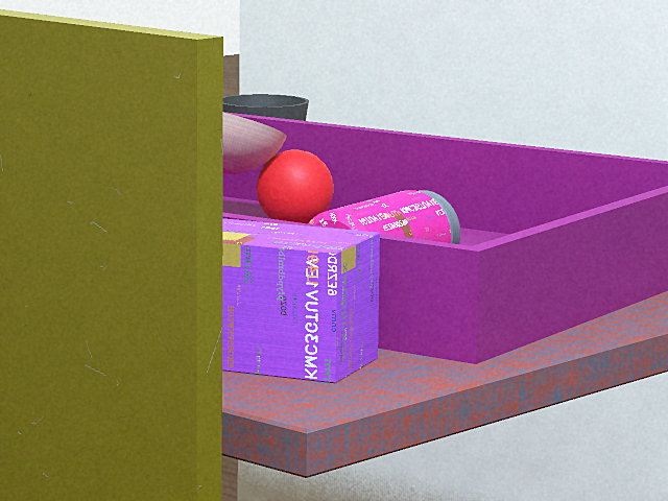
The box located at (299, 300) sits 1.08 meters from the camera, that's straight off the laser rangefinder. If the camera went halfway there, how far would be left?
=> 0.54 meters
